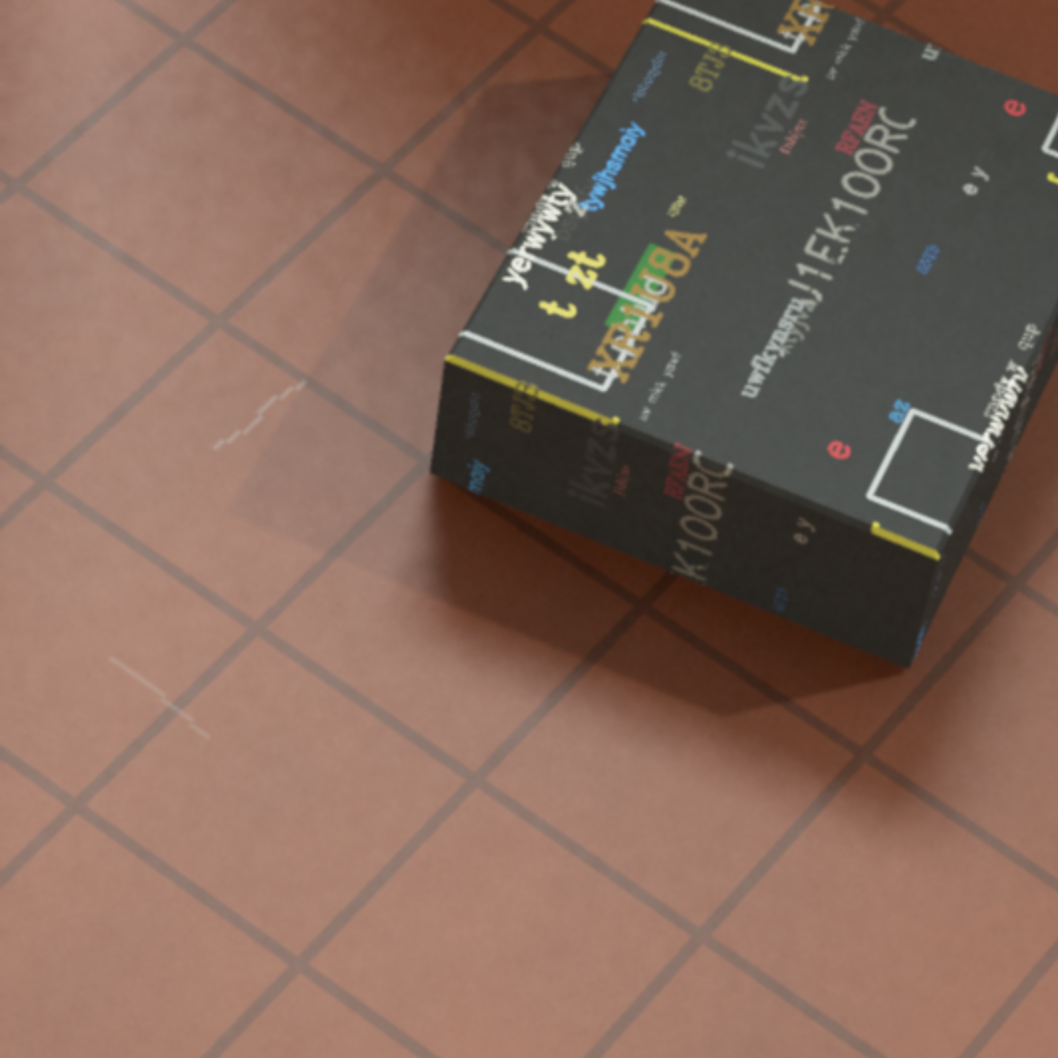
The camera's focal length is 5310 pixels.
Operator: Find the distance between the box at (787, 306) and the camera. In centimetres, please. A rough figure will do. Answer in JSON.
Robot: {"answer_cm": 74}
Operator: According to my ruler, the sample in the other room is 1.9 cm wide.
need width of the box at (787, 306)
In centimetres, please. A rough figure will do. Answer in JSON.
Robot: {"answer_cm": 8}
